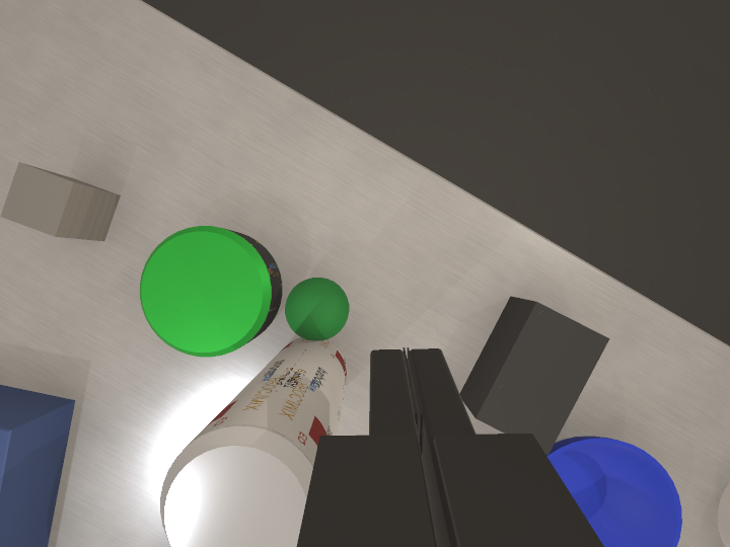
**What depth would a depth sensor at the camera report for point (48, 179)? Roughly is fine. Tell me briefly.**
Its depth is about 19 centimeters.

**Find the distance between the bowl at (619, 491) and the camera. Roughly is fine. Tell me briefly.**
Depth: 22 centimeters.

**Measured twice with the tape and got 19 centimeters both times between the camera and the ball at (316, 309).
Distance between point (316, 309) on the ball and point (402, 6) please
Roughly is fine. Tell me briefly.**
I get 130 centimeters.

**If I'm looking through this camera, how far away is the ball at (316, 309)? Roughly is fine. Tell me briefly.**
The depth is 19 centimeters.

